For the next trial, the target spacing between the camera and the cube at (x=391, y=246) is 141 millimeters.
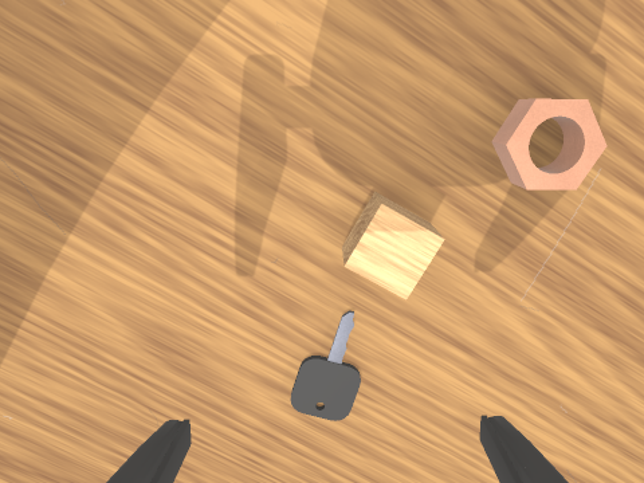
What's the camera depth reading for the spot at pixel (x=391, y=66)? roughly 190 millimeters
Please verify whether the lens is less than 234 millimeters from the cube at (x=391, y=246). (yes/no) yes
